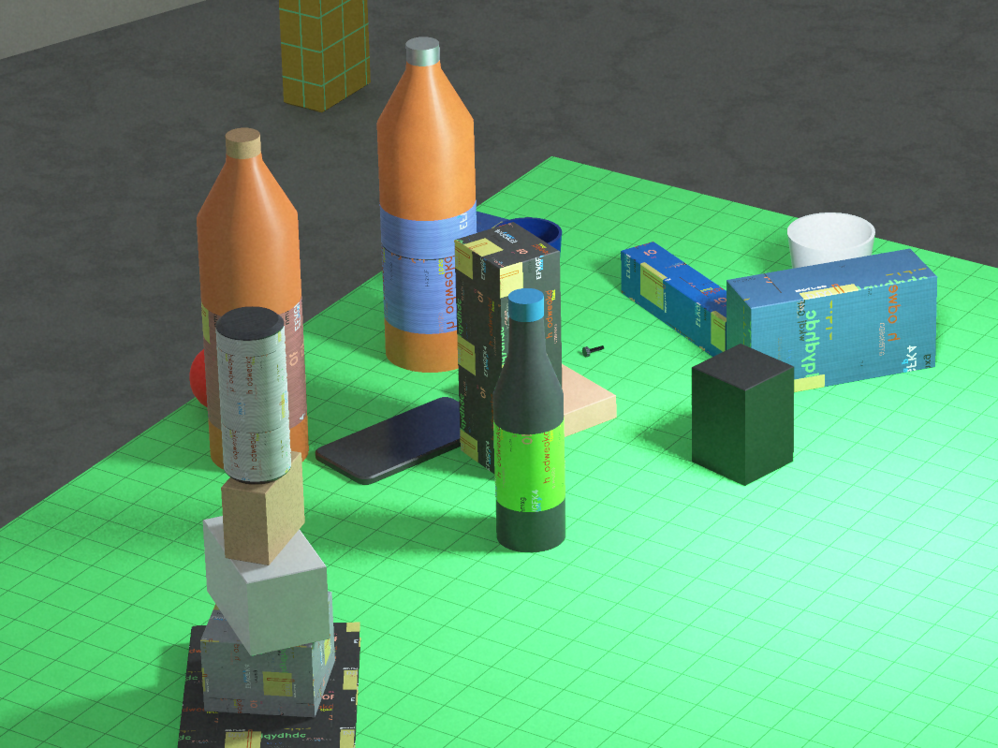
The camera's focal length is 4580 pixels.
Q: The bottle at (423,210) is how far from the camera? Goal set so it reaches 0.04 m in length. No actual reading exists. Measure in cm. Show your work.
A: Physical size ≈ 31.8 cm
Edges: (421, 36), (434, 371)
Apparent size = √((434 - 421)² + (371 - 36)²) = 335 px
Depth = focal length × physical size / apparent size = 4580 × 31.8 / 335 = 434.8 cm
